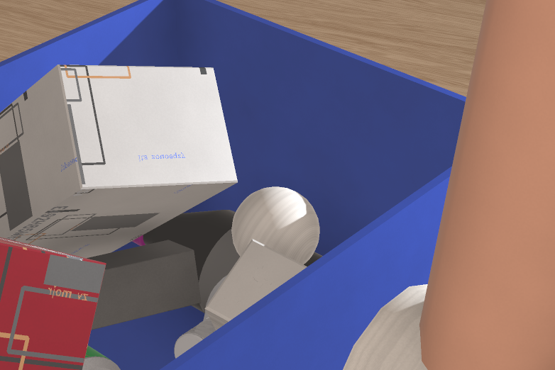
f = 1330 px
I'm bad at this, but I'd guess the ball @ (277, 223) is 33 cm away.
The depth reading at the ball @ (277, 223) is 67.8 cm.
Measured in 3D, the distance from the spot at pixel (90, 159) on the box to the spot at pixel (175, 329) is 22.7 cm.
